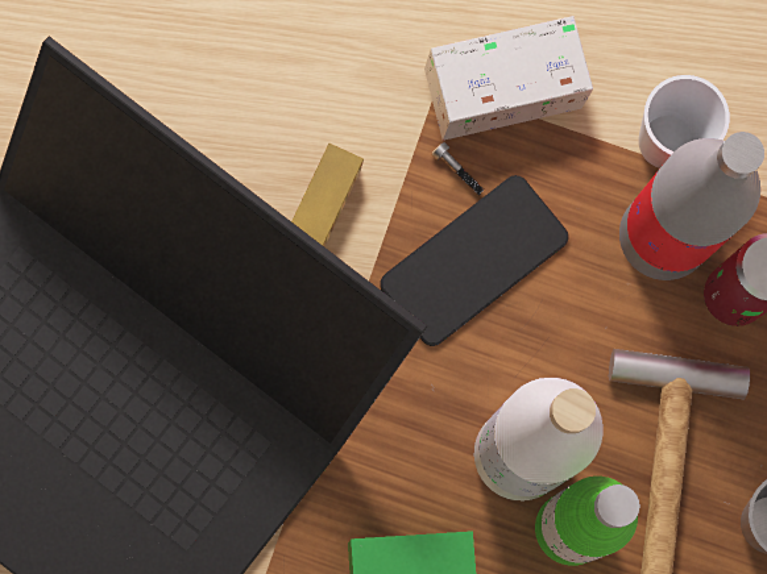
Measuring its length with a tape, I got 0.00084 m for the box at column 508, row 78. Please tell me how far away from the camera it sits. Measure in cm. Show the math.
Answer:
0.00084 m can't be right, so I'll go by the picture.
True span ≈ 12.6 cm
Edge pixels: (431, 95), (584, 60)
Span in pixels = √((584 − 431)² + (95 − 60)²) = 157 px
Focal length ≈ 2390 px
Depth = focal length × true span / span in pixels = 2390 × 12.6 / 157 = 191.8 cm
